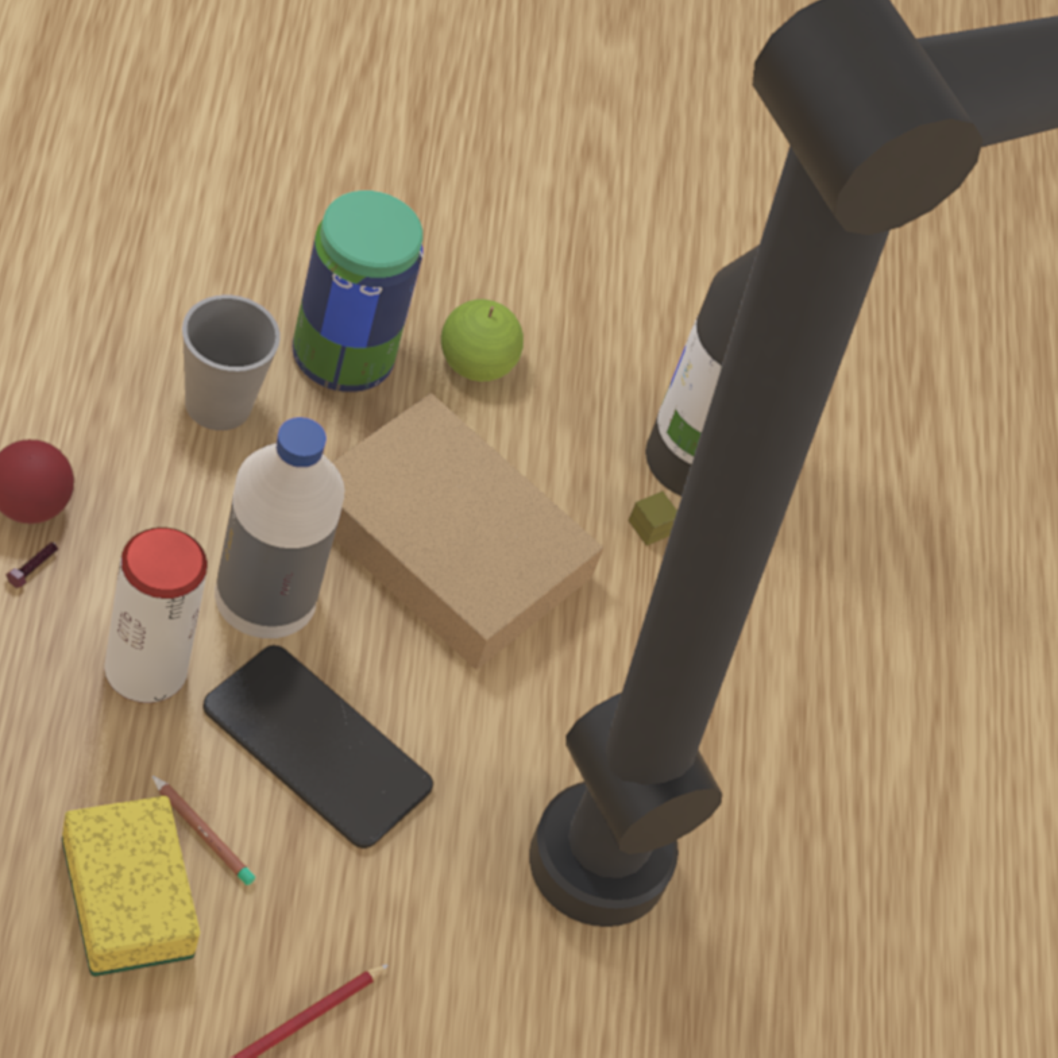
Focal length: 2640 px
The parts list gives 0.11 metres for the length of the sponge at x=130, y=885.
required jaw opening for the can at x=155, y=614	0.05 metres
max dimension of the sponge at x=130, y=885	0.11 metres
